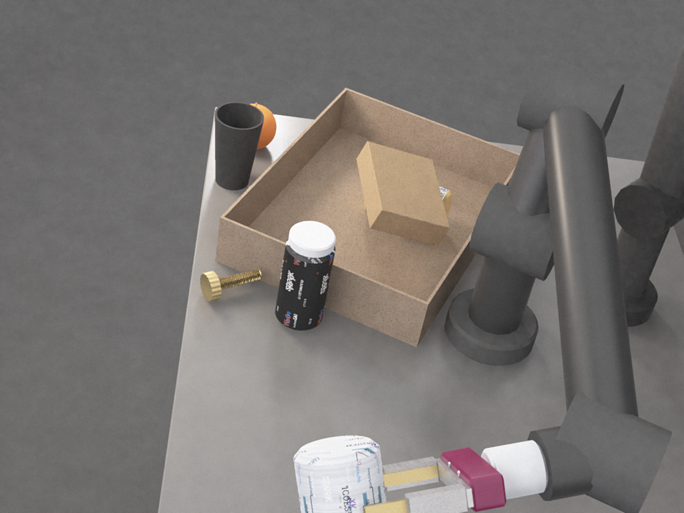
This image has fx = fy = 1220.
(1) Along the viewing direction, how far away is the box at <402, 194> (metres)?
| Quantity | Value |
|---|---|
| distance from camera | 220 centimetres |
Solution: You said it's 2.2 m.
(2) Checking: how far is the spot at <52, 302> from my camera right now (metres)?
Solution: It's 3.34 m away.
